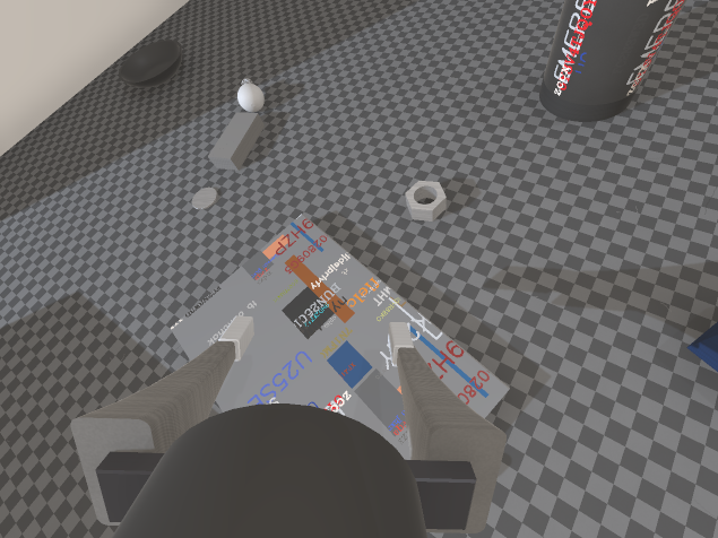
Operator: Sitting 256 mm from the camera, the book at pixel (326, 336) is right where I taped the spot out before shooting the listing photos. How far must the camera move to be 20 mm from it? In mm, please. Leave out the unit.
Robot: 236
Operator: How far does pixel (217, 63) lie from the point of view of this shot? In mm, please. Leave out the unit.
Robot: 510
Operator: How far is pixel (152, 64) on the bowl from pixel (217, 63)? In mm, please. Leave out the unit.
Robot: 120
